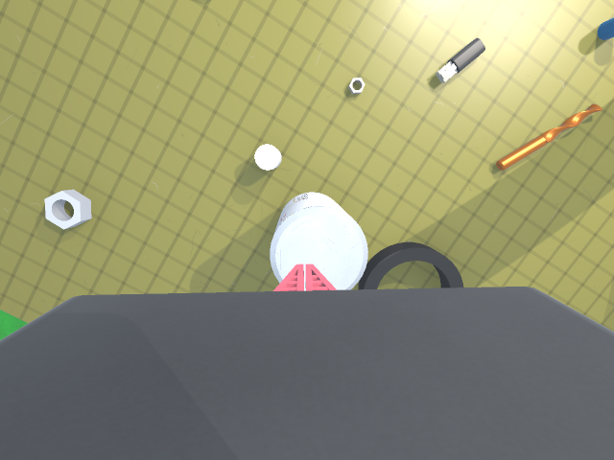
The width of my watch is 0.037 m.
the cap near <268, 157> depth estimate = 0.291 m
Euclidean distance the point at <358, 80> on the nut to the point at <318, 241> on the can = 0.178 m
